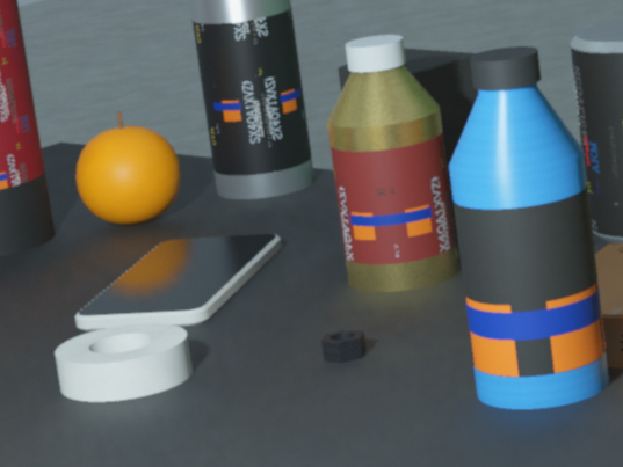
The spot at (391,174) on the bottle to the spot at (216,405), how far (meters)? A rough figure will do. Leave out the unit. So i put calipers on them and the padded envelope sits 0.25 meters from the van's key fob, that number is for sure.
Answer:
0.2
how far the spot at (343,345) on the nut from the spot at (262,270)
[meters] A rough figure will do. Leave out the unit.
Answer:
0.2
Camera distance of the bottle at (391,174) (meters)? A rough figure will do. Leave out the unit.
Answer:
1.5
